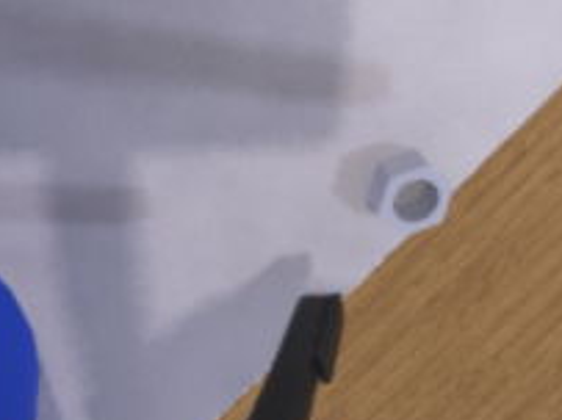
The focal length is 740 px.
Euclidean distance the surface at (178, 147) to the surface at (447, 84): 0.05 m
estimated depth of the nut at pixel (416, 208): 0.14 m
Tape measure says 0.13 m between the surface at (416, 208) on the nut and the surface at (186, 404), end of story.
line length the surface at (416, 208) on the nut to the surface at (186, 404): 0.13 m
